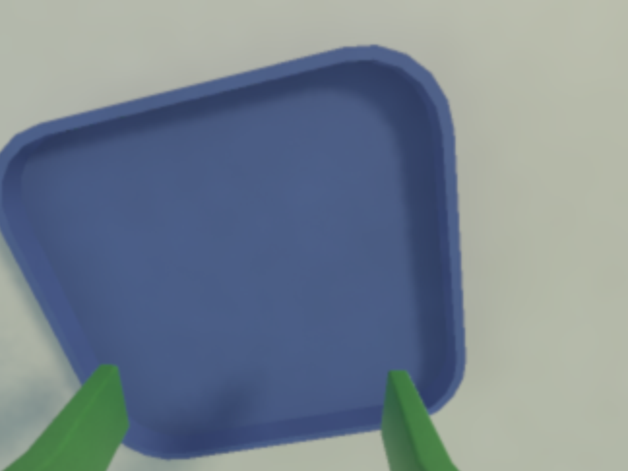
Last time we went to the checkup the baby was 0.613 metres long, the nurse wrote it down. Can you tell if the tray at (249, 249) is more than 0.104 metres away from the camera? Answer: yes
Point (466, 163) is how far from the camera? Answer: 0.127 metres
